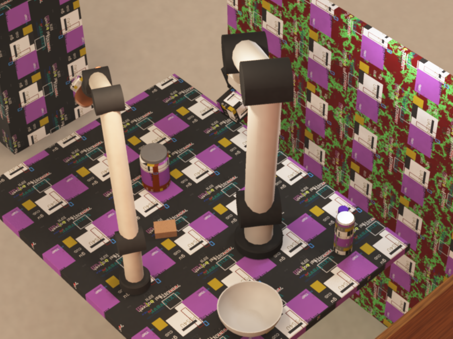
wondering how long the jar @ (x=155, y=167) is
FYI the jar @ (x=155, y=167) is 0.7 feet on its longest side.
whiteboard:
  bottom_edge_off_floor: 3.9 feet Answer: 0.7 feet.
